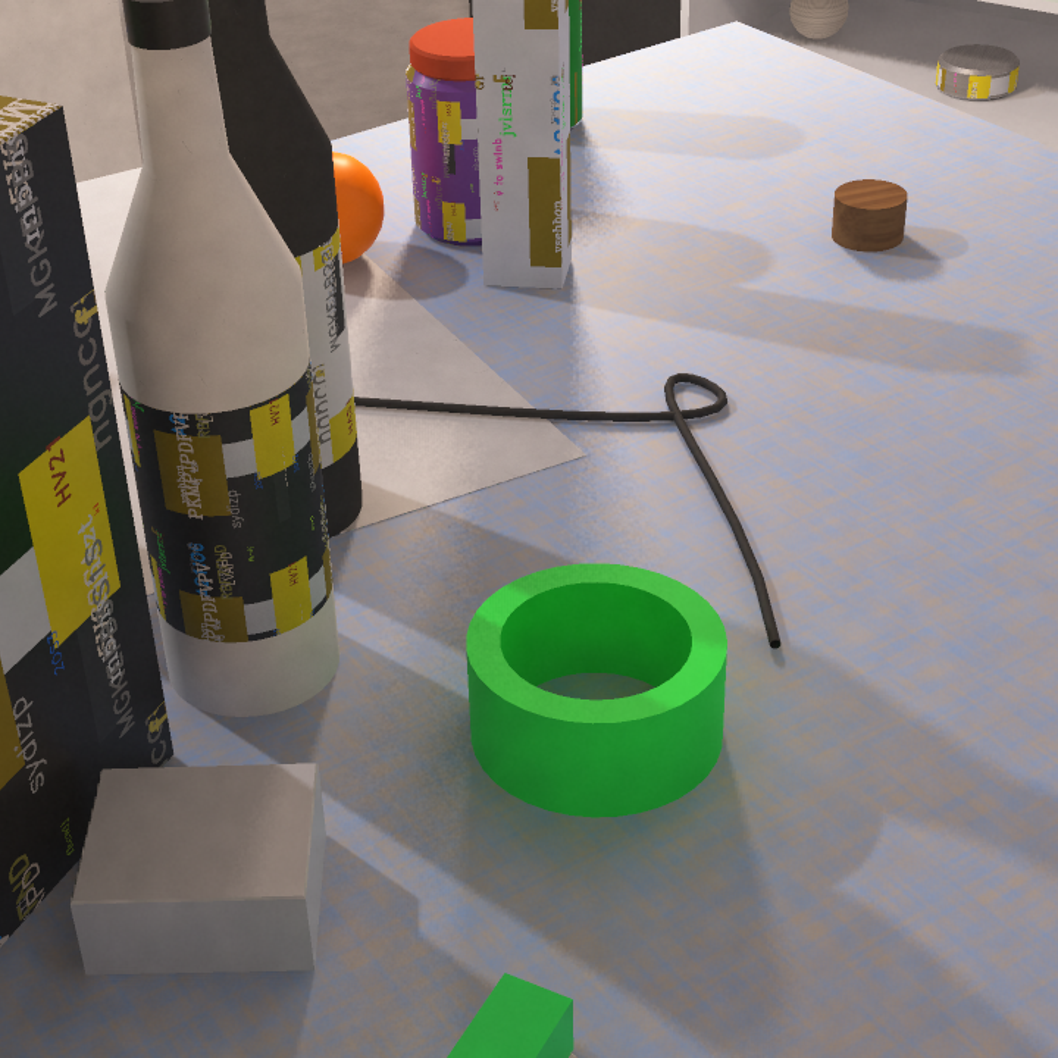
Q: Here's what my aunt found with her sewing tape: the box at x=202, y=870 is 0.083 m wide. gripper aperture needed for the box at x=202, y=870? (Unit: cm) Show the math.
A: True size: about 8.3 cm (as stated)
There's nothing to calculate: the width is 8.3 cm.
